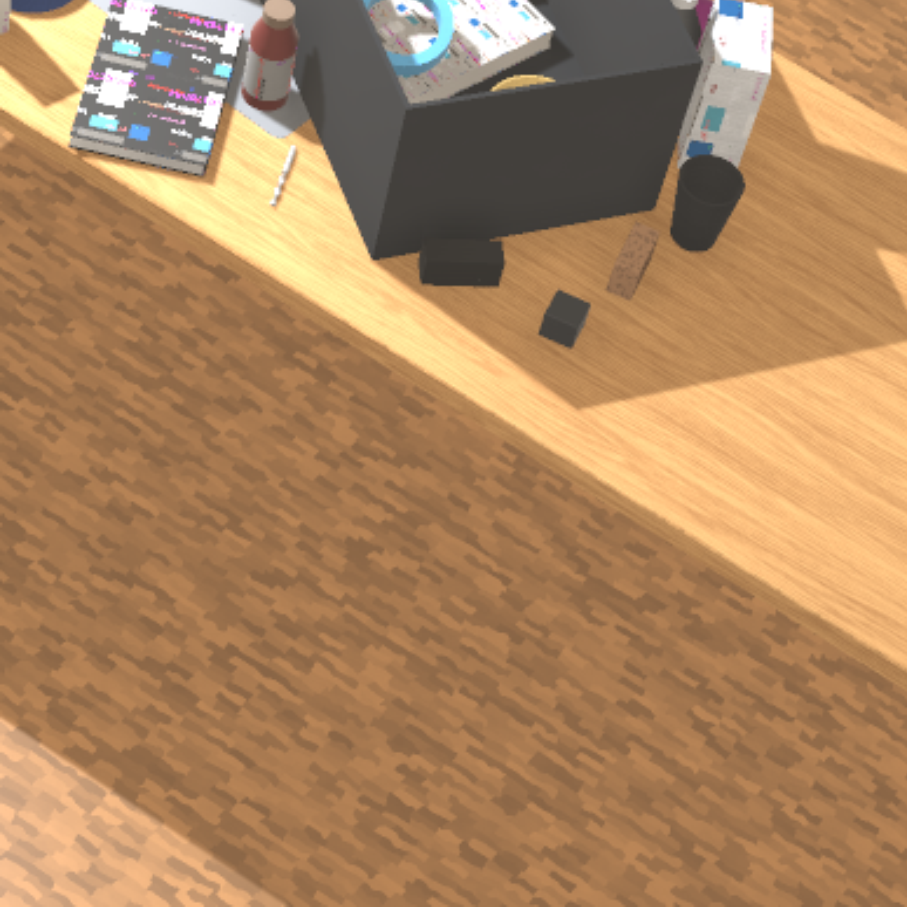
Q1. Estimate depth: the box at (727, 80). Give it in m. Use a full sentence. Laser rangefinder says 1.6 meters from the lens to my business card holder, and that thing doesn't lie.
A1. The camera sees the box at (727, 80) at a depth of 3.02 meters.

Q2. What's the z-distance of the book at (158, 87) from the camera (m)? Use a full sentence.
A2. The scene depth at the book at (158, 87) is 3 meters.

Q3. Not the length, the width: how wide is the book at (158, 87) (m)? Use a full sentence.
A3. The book at (158, 87) has a width of 0.13 meters.

